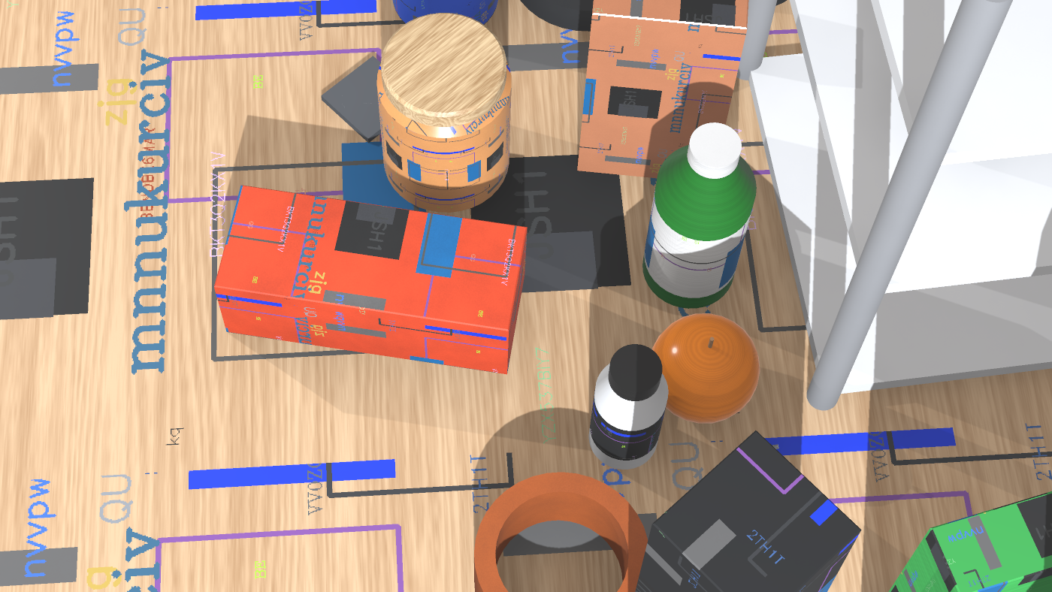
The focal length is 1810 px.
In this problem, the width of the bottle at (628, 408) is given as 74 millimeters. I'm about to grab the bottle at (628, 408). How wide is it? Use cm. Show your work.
Real size ≈ 7.4 cm, as given
There's nothing to calculate: the width is 7.4 cm.
